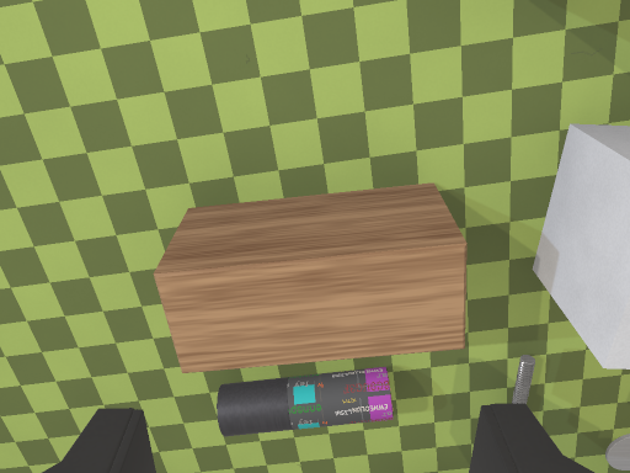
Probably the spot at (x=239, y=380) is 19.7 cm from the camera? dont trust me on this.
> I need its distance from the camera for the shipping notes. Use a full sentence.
The spot at (x=239, y=380) sits 22.9 cm from the camera.
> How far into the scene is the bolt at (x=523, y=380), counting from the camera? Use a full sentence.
The depth at the bolt at (x=523, y=380) is 21.8 cm.
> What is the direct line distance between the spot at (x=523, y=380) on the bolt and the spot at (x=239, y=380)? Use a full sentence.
Going straight from the spot at (x=523, y=380) on the bolt to the spot at (x=239, y=380) covers 11.9 cm.
